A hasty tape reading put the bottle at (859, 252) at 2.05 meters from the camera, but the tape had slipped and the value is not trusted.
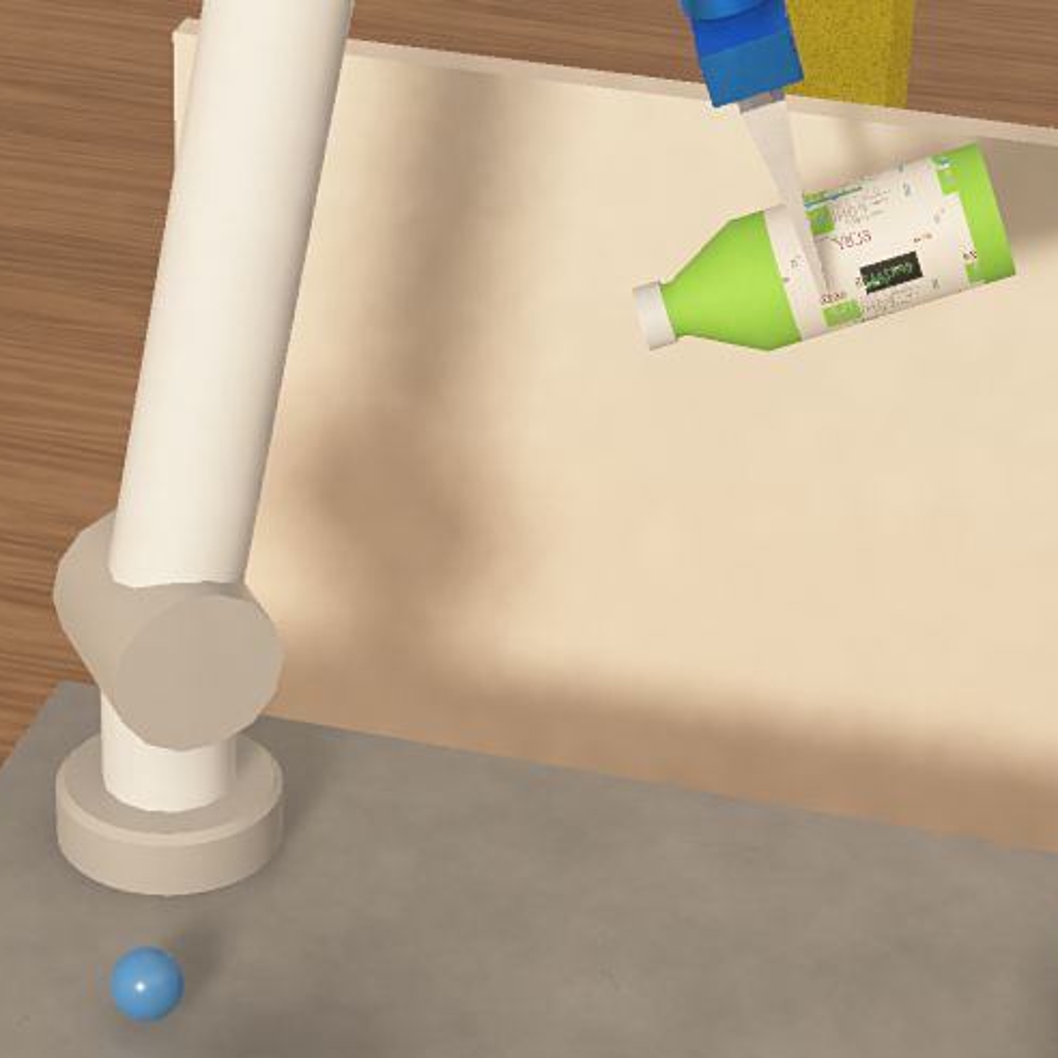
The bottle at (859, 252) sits 1.74 meters from the camera.
